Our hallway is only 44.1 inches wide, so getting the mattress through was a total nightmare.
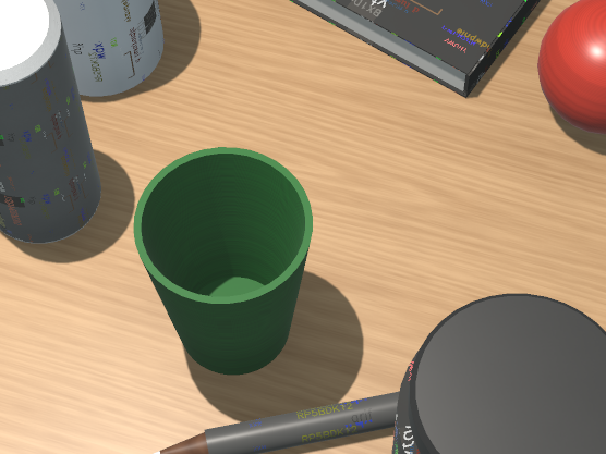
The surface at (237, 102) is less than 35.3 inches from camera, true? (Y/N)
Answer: Y
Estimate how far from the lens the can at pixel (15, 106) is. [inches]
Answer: 24.3
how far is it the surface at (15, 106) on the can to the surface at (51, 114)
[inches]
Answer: 0.8
